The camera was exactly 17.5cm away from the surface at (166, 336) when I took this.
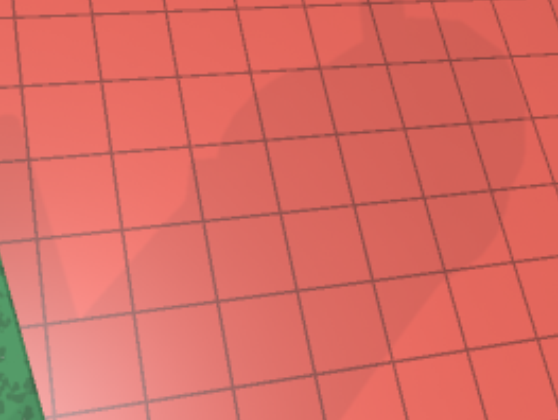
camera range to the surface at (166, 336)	17.5cm.
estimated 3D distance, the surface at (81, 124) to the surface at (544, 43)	13.1cm.
